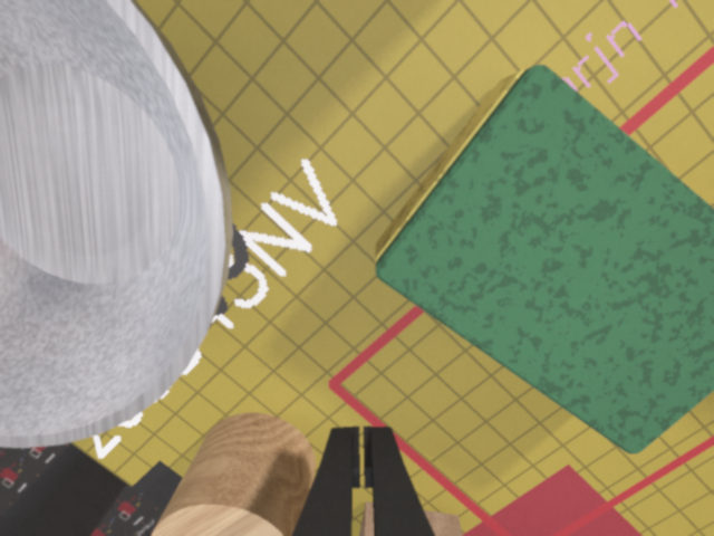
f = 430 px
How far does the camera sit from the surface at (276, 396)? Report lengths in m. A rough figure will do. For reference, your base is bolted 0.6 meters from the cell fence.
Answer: 0.14 meters
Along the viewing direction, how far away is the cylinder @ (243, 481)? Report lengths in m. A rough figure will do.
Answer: 0.11 meters
